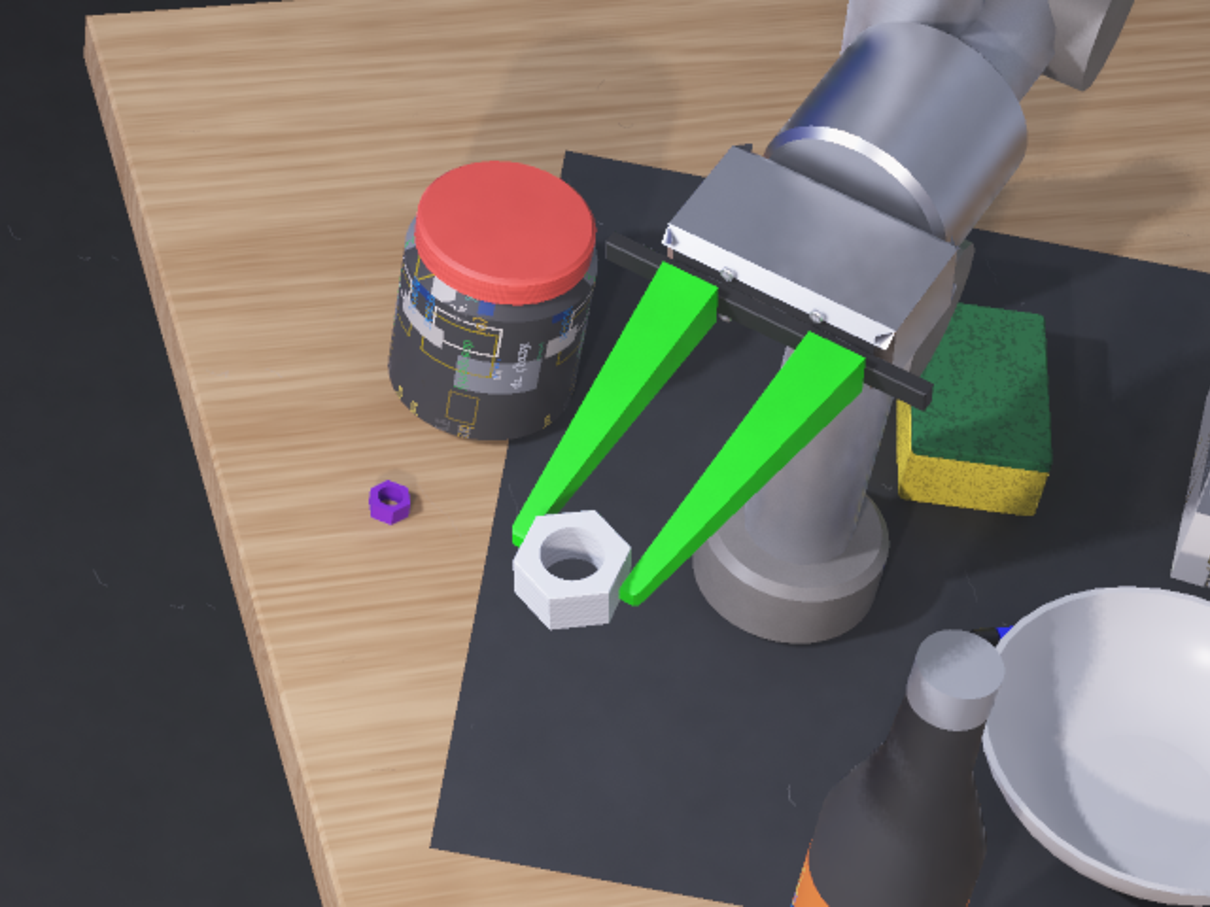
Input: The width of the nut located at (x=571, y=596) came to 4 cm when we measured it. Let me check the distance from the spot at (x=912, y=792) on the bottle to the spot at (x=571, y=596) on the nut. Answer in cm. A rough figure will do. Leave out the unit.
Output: 20
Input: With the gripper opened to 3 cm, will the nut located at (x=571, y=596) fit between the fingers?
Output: No
